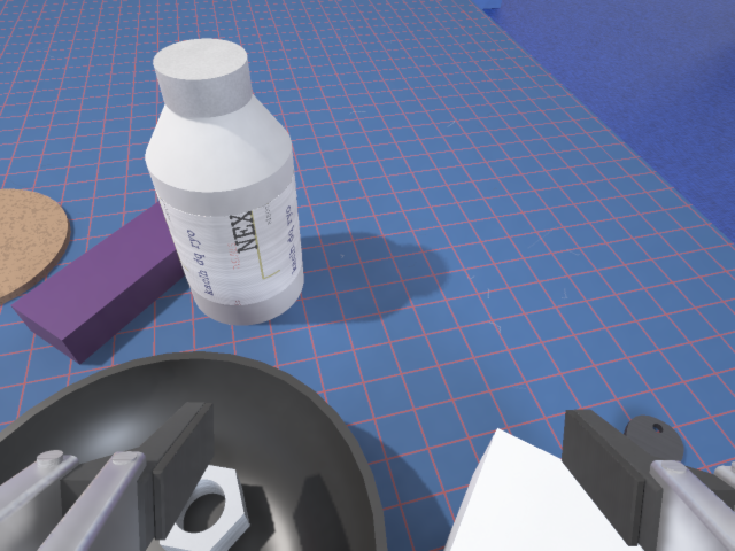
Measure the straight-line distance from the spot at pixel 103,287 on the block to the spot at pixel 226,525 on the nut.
119 millimeters or so.

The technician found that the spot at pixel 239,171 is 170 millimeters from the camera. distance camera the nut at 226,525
154 millimeters from the camera.

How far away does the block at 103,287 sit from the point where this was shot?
215 millimeters from the camera.

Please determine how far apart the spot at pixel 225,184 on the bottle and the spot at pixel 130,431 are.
Straight line: 93 millimeters.

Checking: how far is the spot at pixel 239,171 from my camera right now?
The depth is 170 millimeters.

